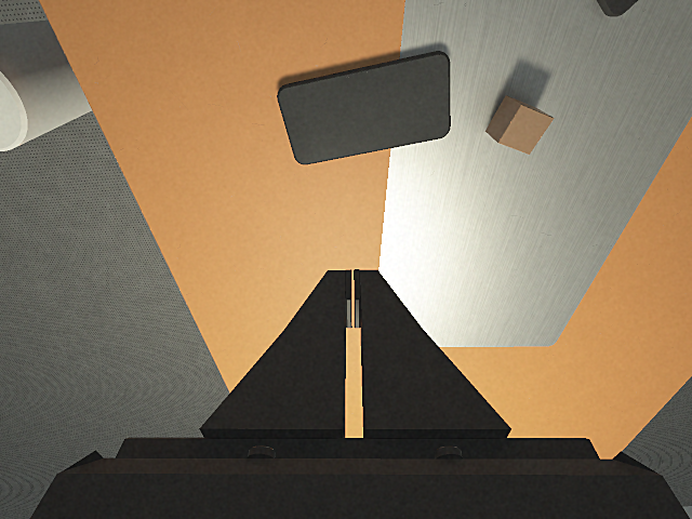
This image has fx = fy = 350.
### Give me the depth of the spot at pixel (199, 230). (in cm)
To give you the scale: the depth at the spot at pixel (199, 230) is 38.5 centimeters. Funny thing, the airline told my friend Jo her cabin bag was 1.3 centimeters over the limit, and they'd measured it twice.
Using the given value, 38.5 cm.

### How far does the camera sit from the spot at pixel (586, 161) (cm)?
That's 34.5 cm.

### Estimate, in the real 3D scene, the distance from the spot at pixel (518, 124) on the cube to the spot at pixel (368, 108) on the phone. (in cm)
It comes to 12.7 cm.

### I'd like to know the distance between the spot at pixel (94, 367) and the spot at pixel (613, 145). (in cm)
I get 251.5 cm.

